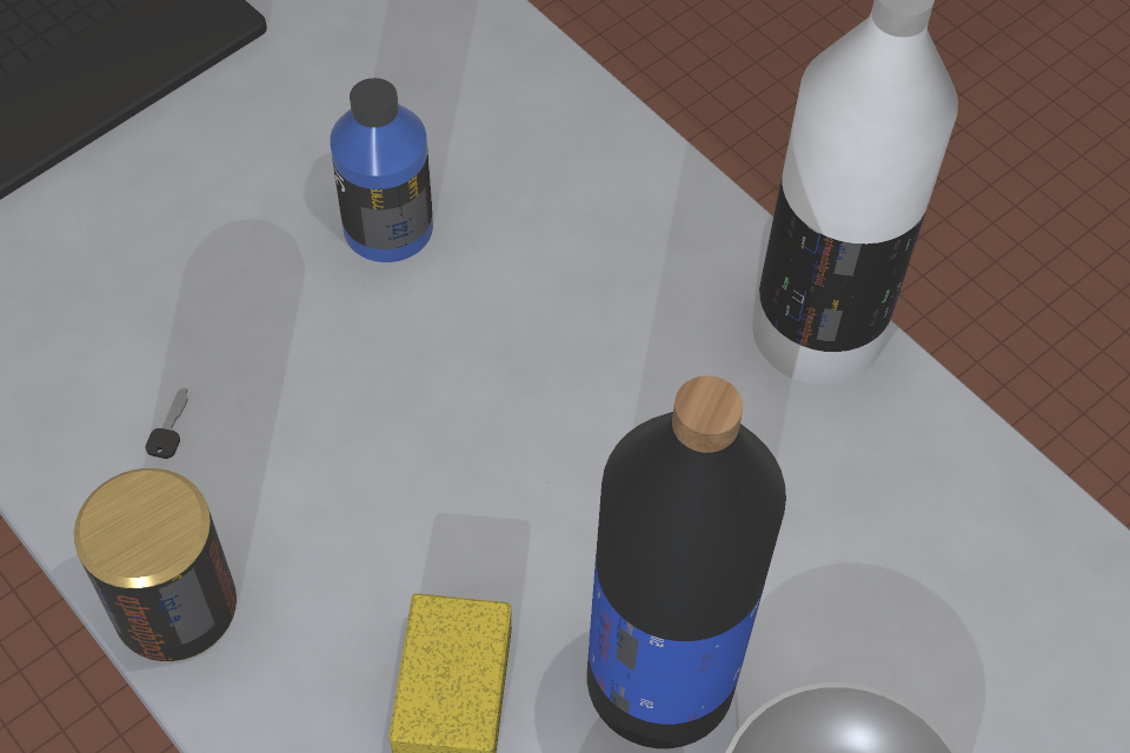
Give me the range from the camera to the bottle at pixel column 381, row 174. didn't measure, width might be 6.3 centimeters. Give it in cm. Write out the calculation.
True size ≈ 6.0 cm
Edges: (336, 176), (428, 163)
Apparent size = √((428 - 336)² + (176 - 163)²) = 93 px
Focal length ≈ 1690 px
Distance from the camera = focal length × true size / apparent size = 1690 × 6.0 / 93 = 109.0 cm
